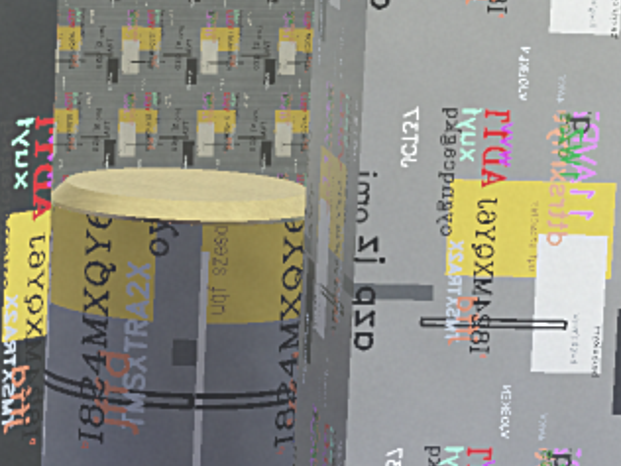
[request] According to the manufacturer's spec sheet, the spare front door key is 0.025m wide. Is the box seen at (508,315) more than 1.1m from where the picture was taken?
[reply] nope
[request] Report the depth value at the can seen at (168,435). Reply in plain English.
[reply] Its depth is about 1.073m.
